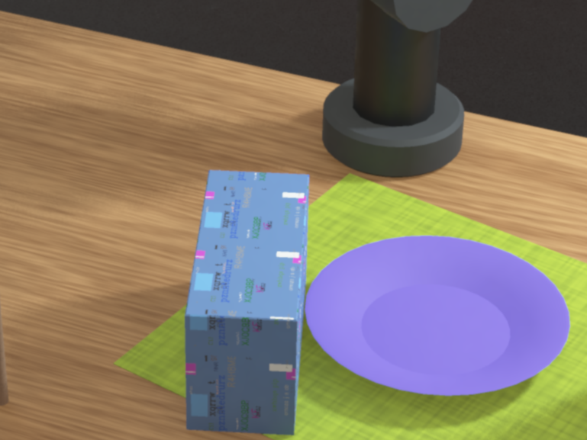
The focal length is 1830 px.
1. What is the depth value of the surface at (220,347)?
About 1152 mm
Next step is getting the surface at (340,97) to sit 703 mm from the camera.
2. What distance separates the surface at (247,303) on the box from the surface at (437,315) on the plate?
About 195 mm
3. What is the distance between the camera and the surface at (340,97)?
About 1482 mm
